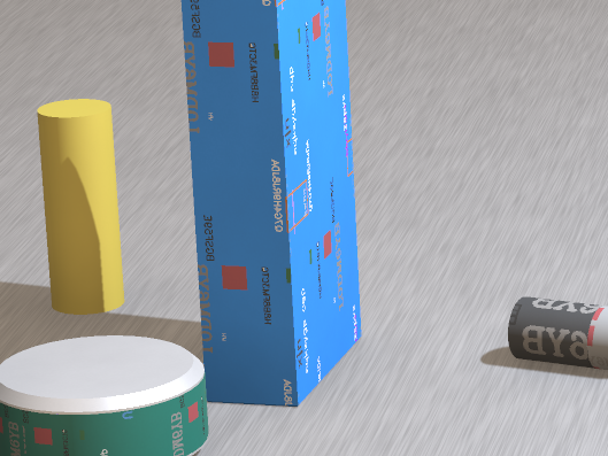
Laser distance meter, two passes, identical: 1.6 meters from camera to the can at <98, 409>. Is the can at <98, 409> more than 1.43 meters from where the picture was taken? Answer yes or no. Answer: Yes.
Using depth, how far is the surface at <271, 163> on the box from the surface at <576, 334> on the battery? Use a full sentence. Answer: The direct distance between the surface at <271, 163> on the box and the surface at <576, 334> on the battery works out to 0.18 meters.
